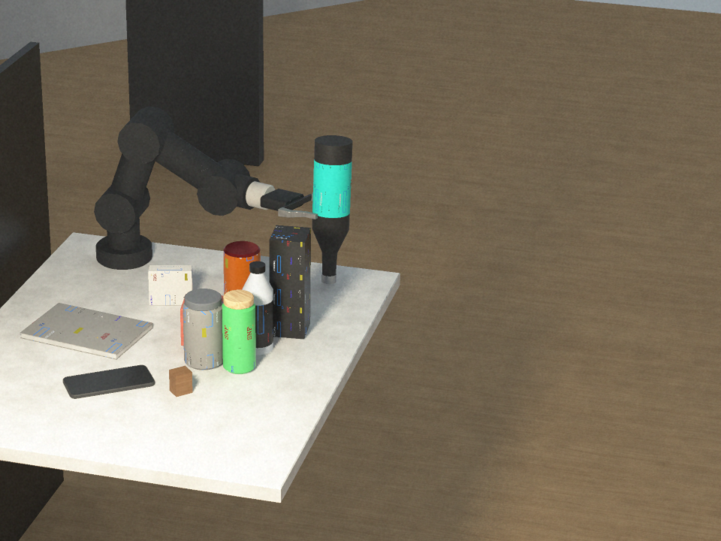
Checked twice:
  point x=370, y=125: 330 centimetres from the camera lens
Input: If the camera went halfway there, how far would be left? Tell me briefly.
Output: Going by the figure you gave, it's 165 centimetres.
